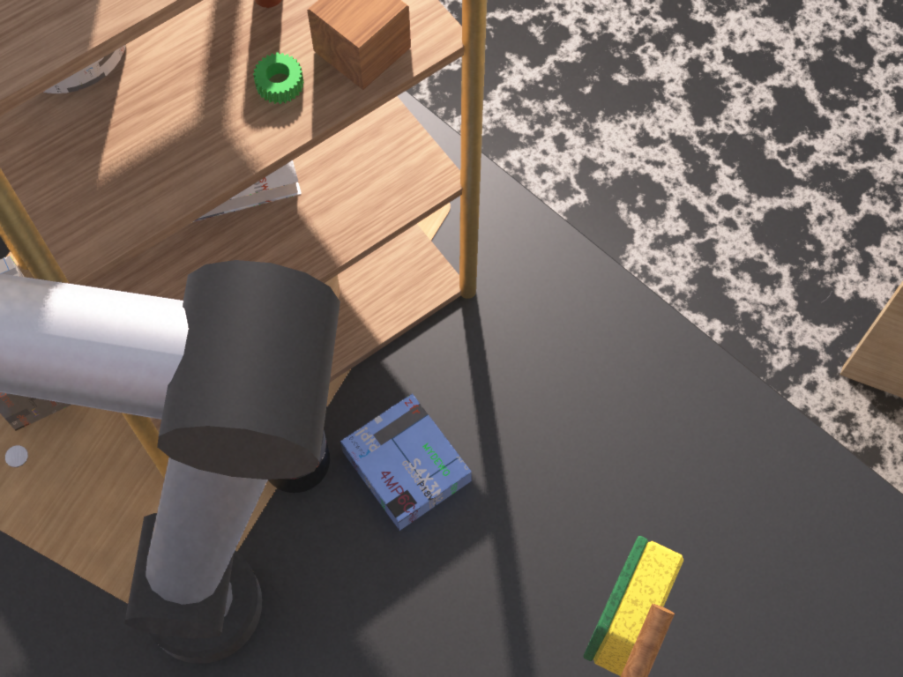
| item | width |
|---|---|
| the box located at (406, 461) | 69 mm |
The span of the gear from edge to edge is 26 mm.
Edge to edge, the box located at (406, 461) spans 69 mm.
